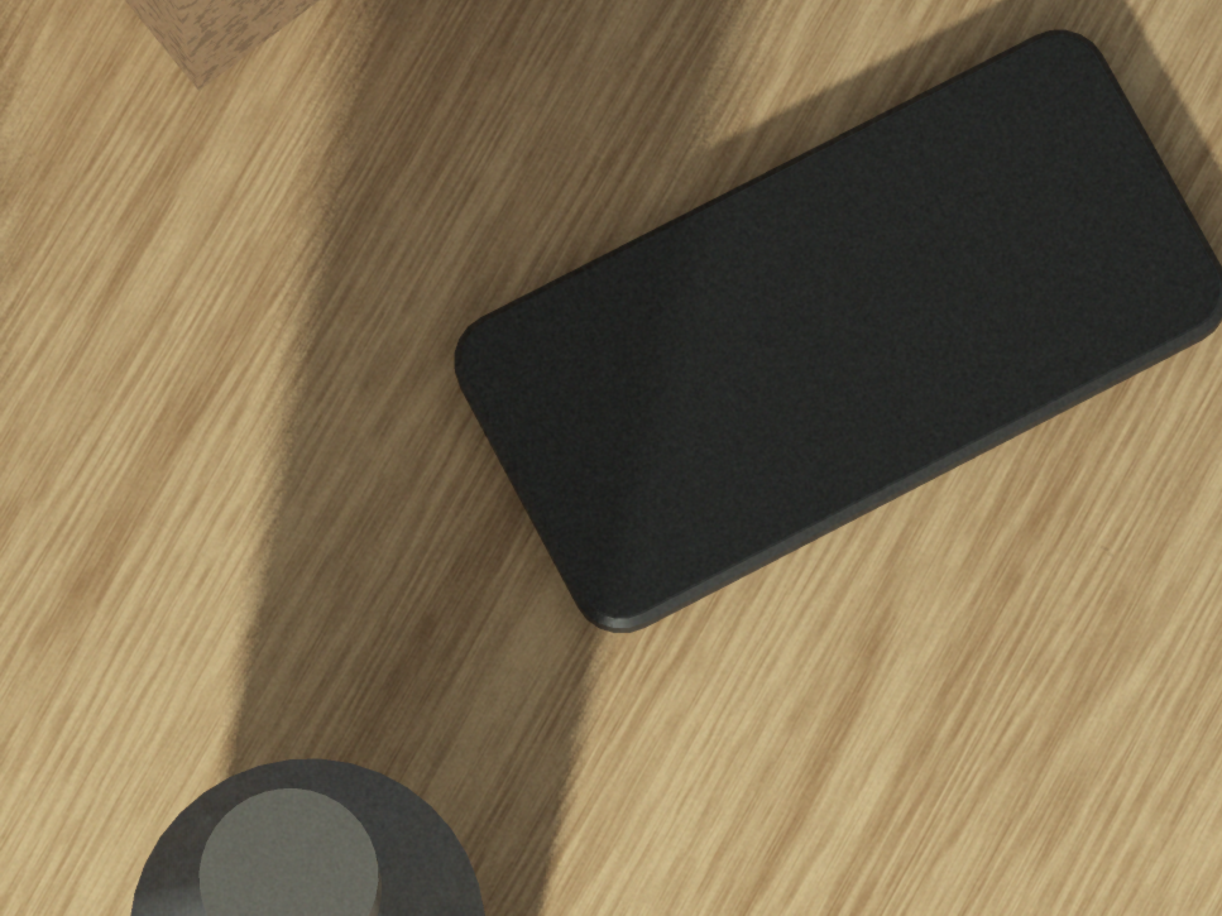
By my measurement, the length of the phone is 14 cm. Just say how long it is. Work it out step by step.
True span ≈ 14.0 cm (given)
No estimate is needed, so the answer is 14.0 cm.
